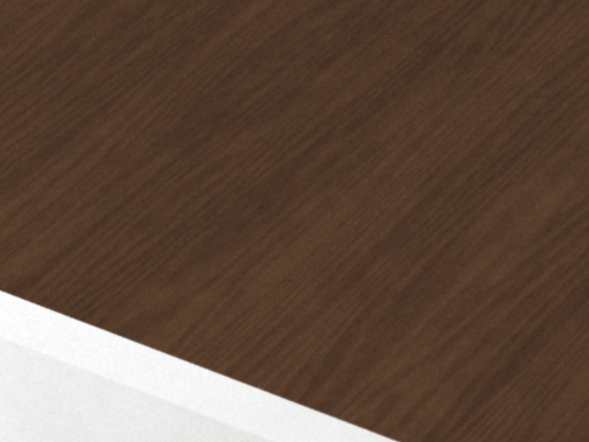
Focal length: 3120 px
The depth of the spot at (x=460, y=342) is 301.3 cm.
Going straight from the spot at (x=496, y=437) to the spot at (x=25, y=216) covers 57.9 cm.
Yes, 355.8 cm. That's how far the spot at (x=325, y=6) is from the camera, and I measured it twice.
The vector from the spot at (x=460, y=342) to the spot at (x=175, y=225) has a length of 33.9 cm.
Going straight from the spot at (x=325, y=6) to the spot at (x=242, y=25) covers 10.7 cm.
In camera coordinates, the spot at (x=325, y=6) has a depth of 355.8 cm.
